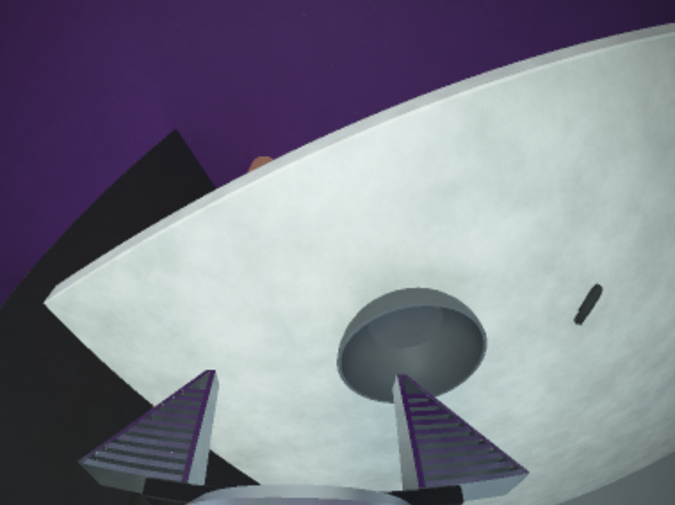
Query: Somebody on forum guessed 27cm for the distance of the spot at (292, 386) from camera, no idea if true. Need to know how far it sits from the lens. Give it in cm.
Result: Around 37cm.
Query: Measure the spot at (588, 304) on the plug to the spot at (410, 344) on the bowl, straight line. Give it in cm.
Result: ~17cm
